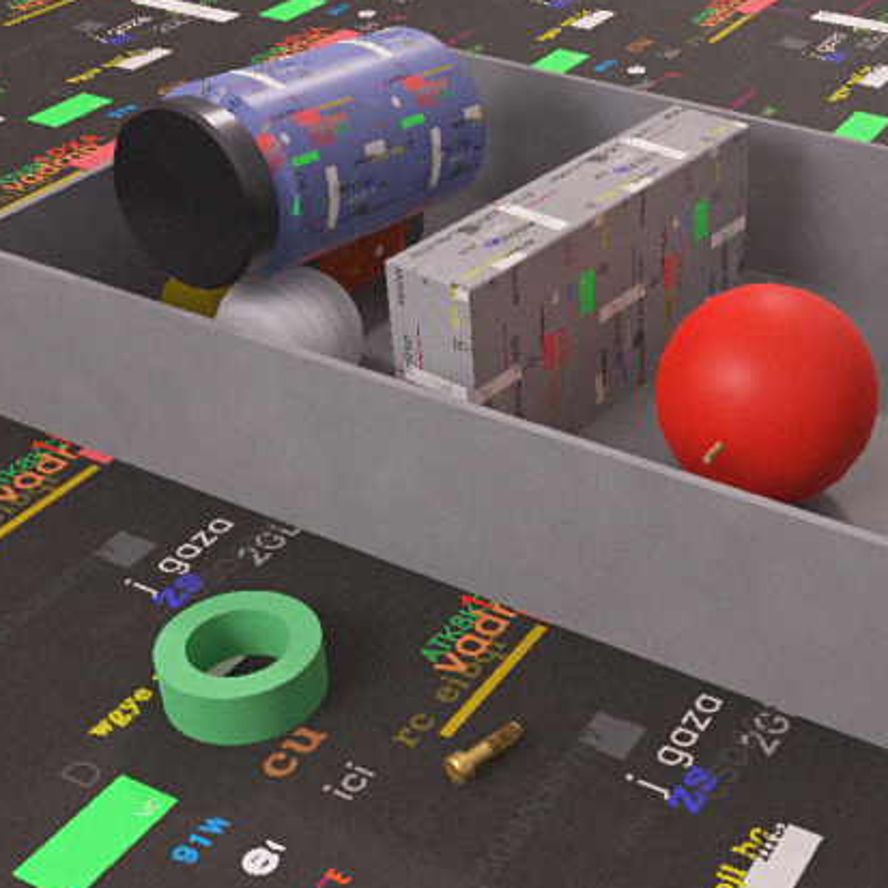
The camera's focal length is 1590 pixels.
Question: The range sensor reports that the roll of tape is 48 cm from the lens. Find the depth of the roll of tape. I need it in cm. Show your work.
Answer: Depth = 48.0 cm (your figure)
No estimate is needed, so the answer is 48.0 cm.
